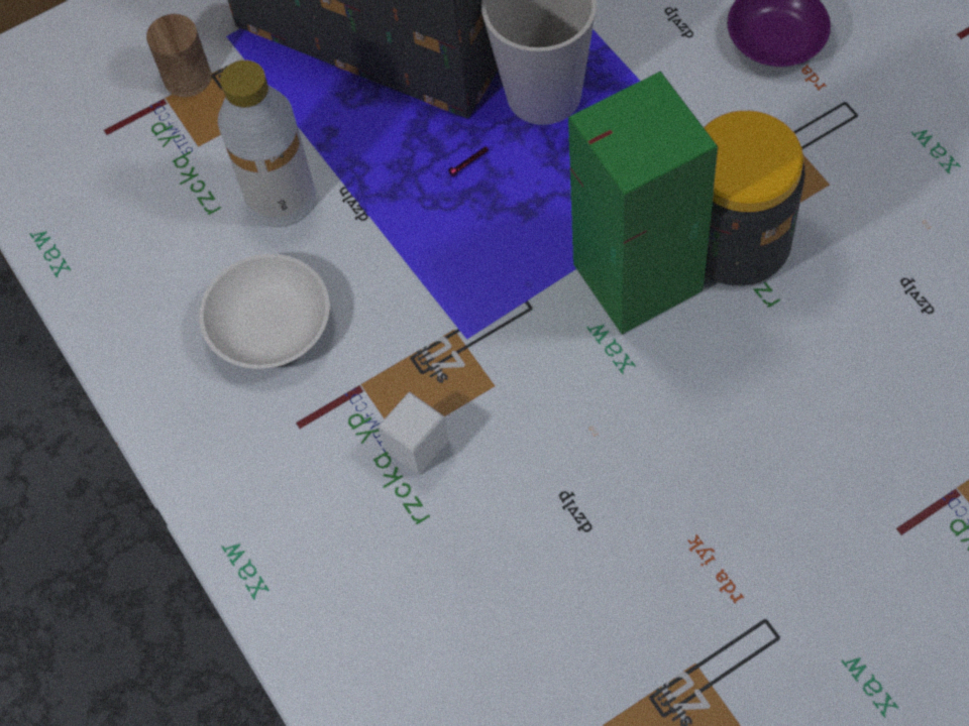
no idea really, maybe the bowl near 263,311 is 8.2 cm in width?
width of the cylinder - 3.7 cm
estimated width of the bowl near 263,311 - 9.2 cm
